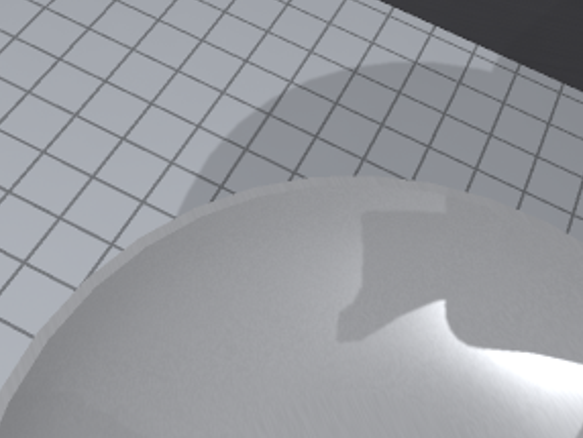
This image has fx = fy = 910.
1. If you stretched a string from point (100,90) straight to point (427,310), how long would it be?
0.134 m
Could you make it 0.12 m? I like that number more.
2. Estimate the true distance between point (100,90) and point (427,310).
0.134 m
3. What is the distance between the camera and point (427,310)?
0.261 m
